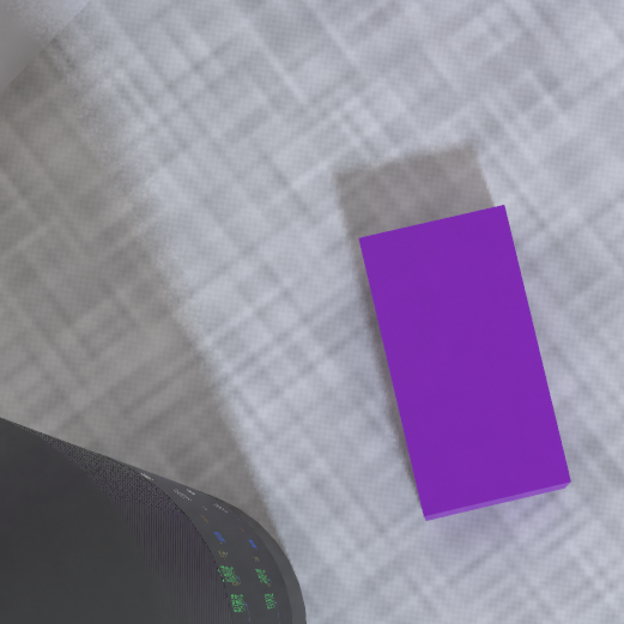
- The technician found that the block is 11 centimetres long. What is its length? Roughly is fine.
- According to the information above, 11 centimetres.
